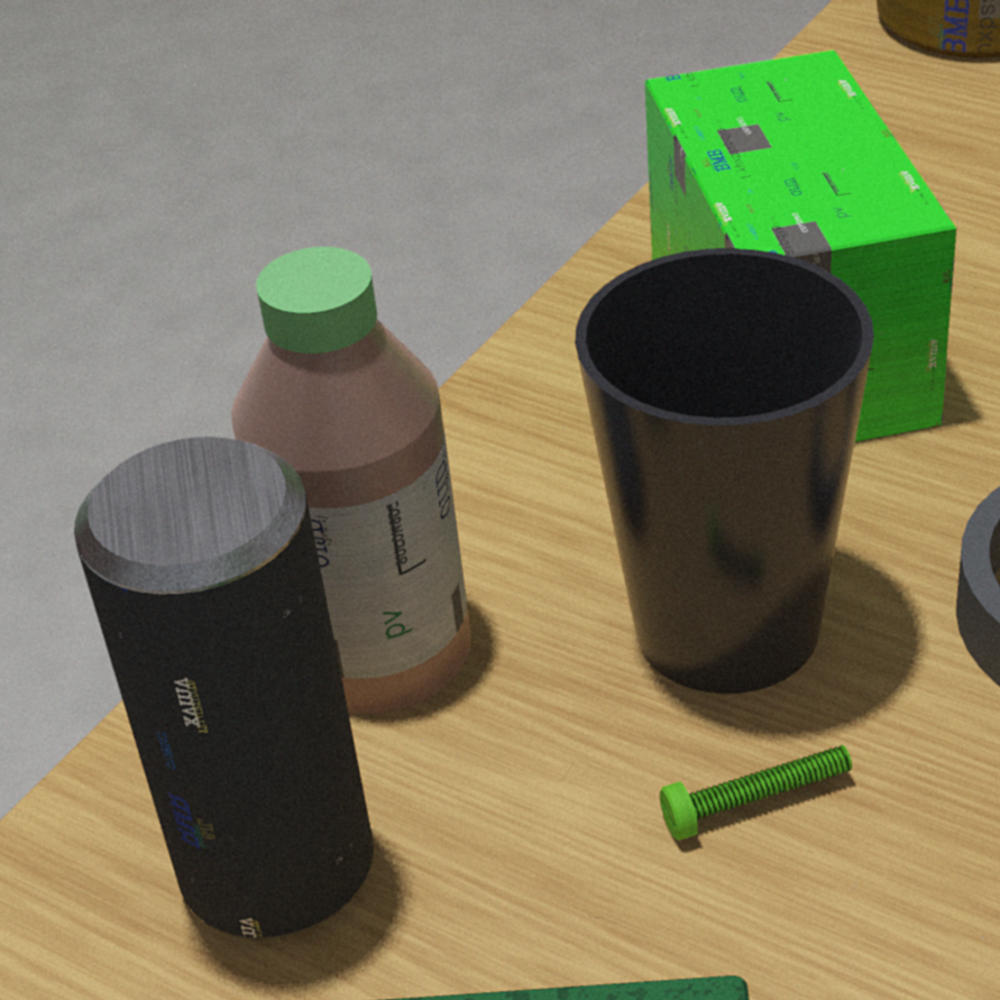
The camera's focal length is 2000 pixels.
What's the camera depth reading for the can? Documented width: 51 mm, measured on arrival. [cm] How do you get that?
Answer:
True size = 5.1 cm (from the question)
Edges: (128, 718), (337, 656)
Apparent size = √((337 − 128)² + (718 − 656)²) = 218 px
Distance = focal length × true size / apparent size = 2000 × 5.1 / 218 = 46.8 cm
